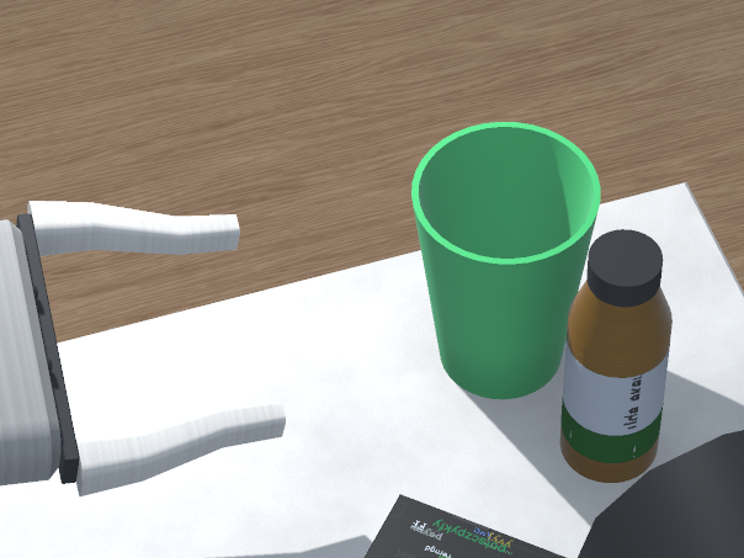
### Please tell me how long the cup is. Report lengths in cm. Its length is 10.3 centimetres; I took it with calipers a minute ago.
10.3 centimetres.

